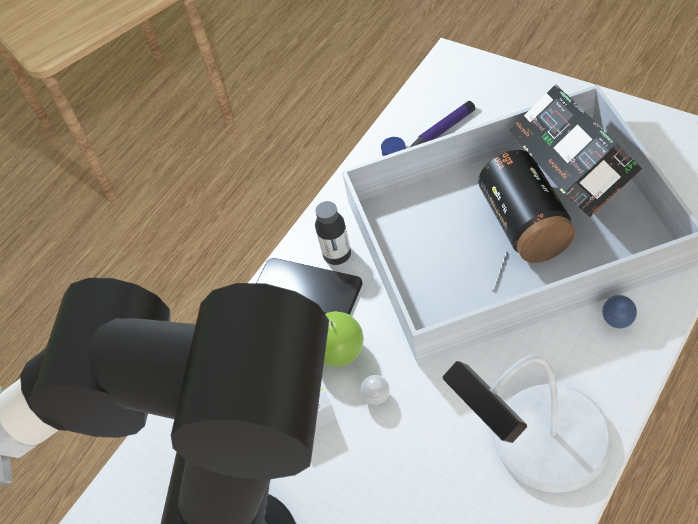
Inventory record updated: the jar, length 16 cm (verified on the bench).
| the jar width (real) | 8 cm |
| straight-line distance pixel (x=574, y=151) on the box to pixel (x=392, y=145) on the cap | 31 cm |
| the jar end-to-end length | 16 cm |
